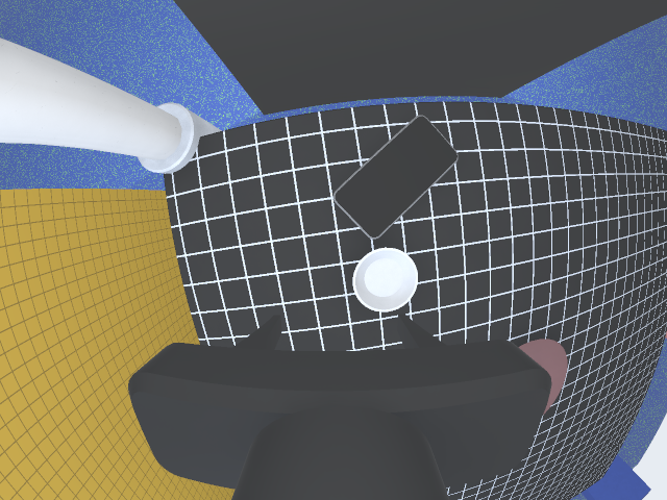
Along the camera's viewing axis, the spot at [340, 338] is 355 millimeters out.
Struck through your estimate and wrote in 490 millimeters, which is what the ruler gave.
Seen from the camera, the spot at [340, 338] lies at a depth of 490 millimeters.
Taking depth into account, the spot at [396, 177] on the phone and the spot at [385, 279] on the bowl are 165 millimeters apart.
